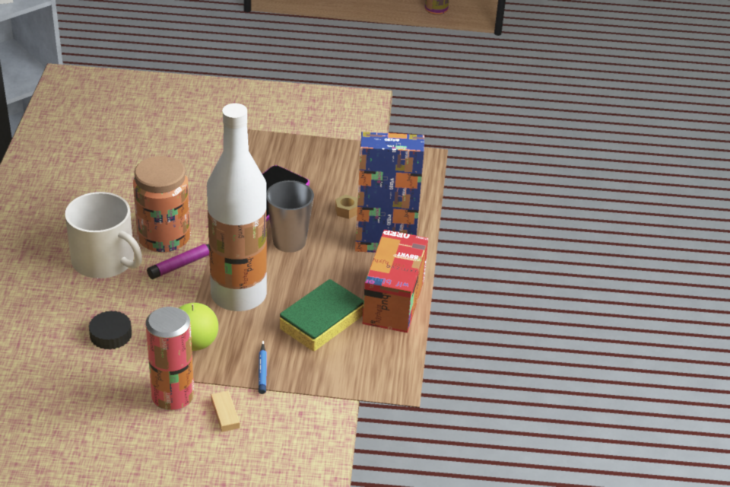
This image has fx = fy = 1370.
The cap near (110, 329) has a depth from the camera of 5.8 ft.
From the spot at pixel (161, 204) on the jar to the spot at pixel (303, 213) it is 0.6 ft.
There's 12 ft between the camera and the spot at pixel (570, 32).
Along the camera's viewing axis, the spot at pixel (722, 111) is 11.2 ft out.
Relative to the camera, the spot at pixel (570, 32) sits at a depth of 12 ft.
